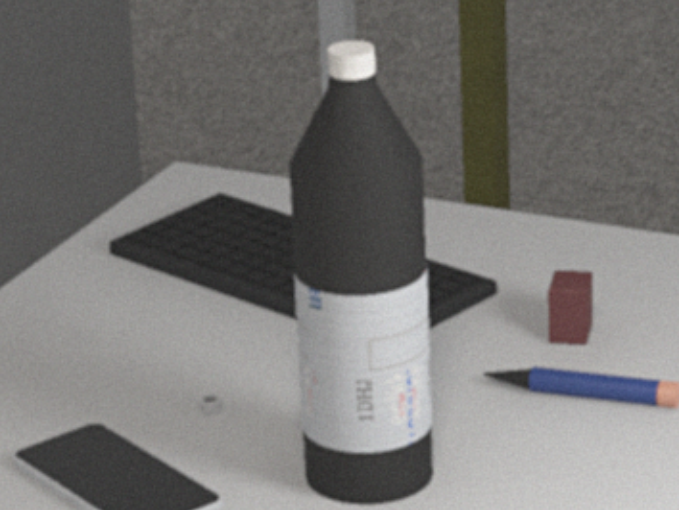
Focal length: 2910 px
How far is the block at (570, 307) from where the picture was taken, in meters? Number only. 2.17
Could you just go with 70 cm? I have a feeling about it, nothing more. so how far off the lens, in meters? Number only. 2.17
